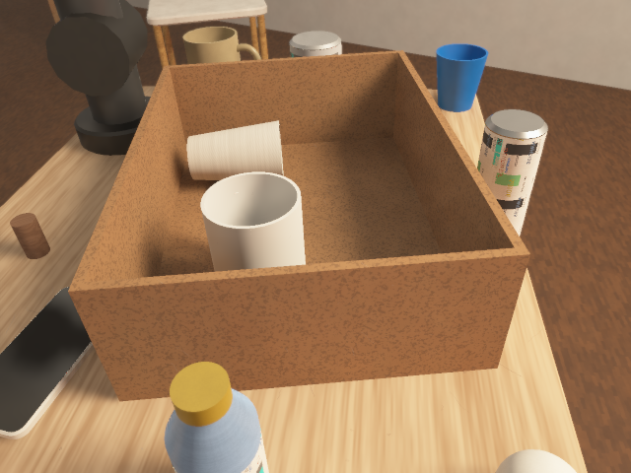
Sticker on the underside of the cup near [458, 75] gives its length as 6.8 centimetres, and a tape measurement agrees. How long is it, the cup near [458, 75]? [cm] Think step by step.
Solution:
True size = 6.8 cm, as given
So the length is 6.8 cm.
